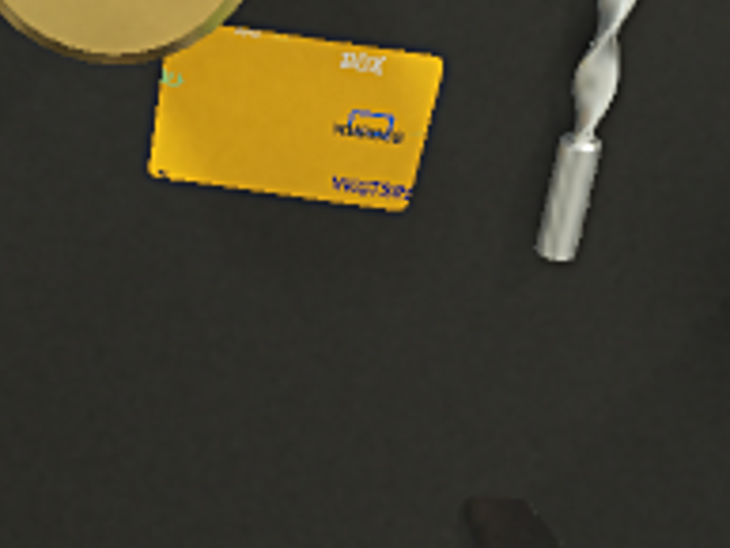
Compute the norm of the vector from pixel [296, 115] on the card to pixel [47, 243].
approximately 9.6 cm
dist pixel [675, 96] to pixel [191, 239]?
approximately 16 cm
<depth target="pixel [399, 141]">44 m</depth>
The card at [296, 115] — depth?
approximately 43.7 cm
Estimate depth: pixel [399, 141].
About 44.5 cm, going by the photo. Is 44 m a typo?
